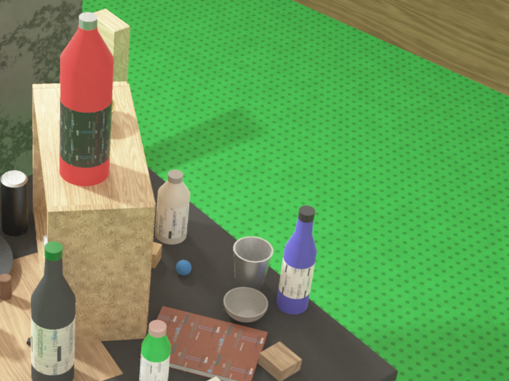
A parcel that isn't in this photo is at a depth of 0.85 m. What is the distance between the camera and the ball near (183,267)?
2.58 m

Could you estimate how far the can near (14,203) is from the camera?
2.6 m

